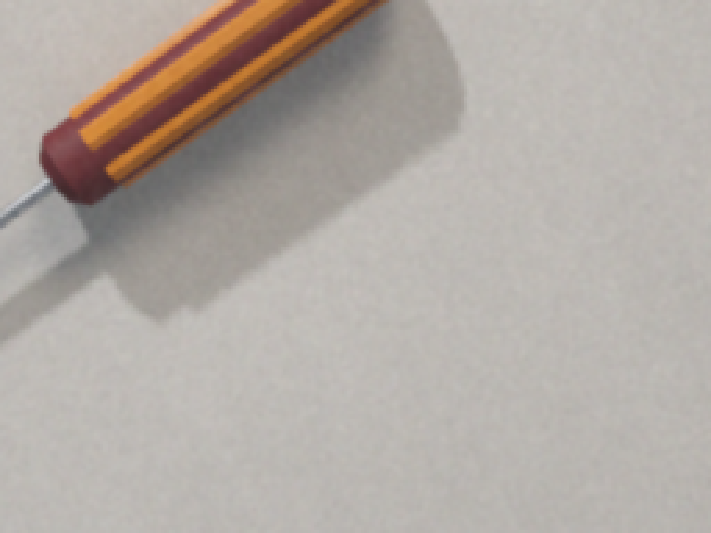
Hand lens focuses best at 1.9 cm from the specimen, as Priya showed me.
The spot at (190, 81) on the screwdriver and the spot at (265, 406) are 7.1 cm apart.
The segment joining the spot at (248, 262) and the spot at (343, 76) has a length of 4 cm.
